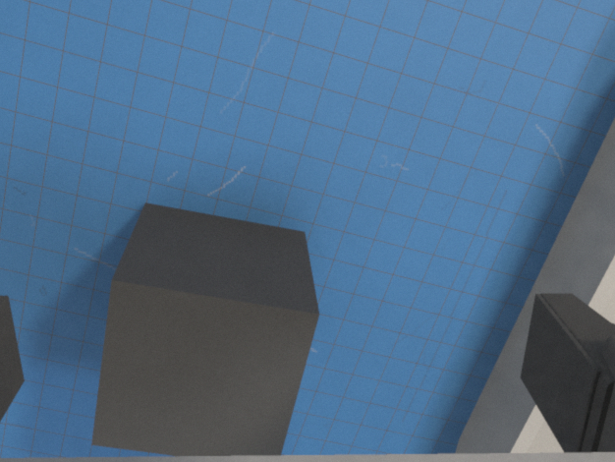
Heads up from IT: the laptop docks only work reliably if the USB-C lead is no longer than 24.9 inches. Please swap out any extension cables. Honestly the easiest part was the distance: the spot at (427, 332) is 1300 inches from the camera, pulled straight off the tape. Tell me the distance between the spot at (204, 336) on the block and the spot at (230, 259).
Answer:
0.8 inches
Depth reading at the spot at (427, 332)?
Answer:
It looks closer to 7.5 inches, so I'd double-check that 1300 inches.
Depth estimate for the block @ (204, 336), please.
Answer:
5.3 inches
